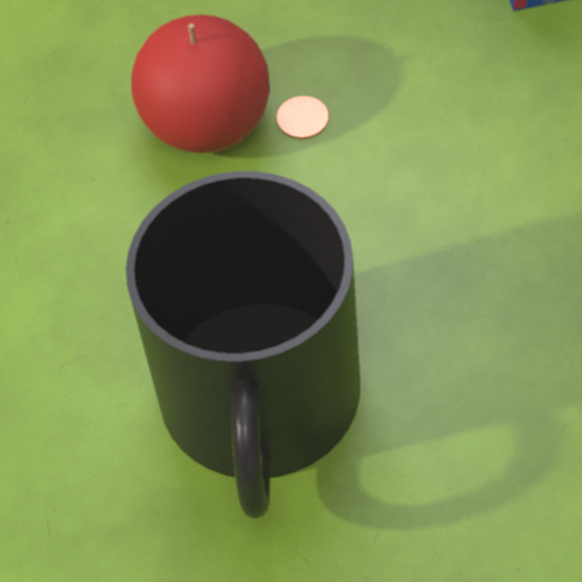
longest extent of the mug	12.3 centimeters
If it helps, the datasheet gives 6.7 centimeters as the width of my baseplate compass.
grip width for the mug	8.1 centimeters
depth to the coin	77.9 centimeters
